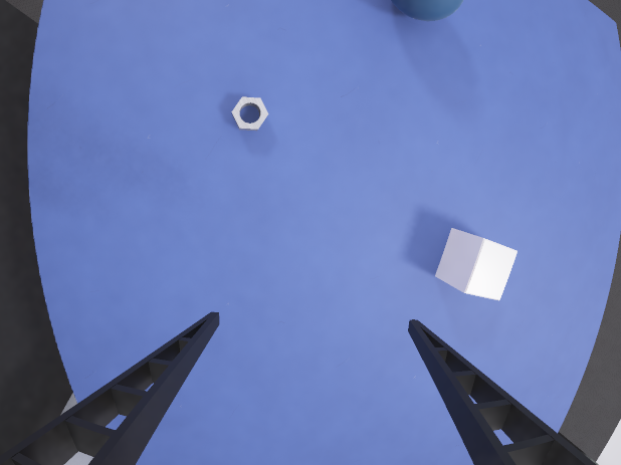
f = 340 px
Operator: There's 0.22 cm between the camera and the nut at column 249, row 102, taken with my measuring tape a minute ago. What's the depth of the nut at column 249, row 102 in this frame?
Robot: That 0.22 cm doesn't fit this picture. I'd estimate 18.8 cm.
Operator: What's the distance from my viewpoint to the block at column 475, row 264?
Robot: Around 21.2 cm
